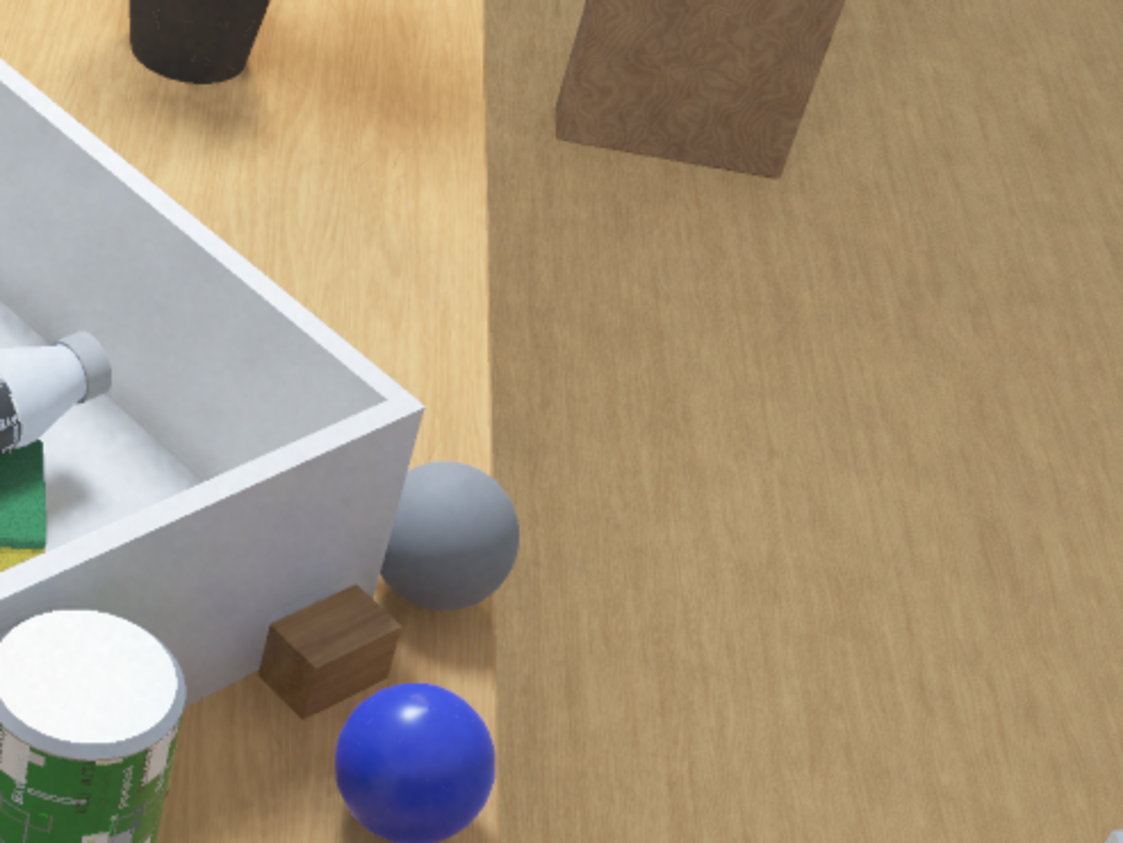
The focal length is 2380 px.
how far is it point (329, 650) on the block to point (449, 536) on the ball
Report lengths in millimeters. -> 77
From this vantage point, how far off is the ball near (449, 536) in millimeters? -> 1029
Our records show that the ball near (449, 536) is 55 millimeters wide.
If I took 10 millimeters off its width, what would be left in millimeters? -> 45
